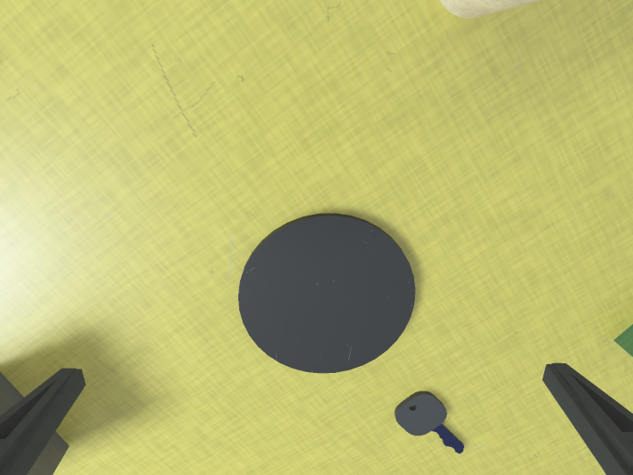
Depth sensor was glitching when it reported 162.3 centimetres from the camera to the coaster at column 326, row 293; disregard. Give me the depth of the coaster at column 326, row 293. ~21.3 centimetres
